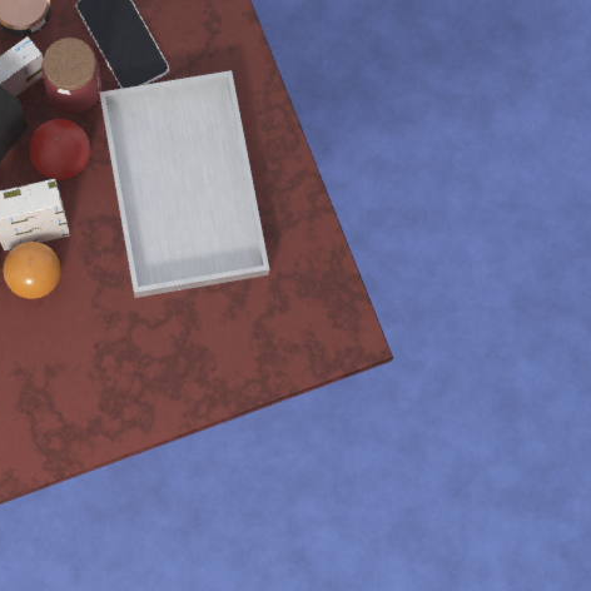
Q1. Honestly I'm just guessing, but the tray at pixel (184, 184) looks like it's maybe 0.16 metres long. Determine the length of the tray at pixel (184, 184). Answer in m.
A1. Maybe 0.3 metres.

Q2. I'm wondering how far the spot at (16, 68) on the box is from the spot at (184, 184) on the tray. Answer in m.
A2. Close to 0.28 metres.

